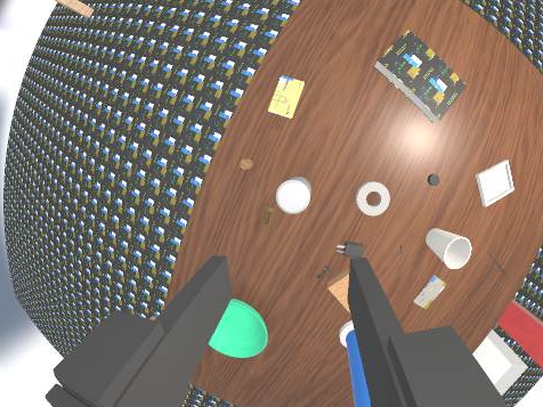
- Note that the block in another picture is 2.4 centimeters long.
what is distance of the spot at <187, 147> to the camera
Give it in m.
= 1.476
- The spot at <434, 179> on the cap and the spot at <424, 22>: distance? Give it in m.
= 0.398
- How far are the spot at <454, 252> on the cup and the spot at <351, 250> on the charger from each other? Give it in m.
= 0.229
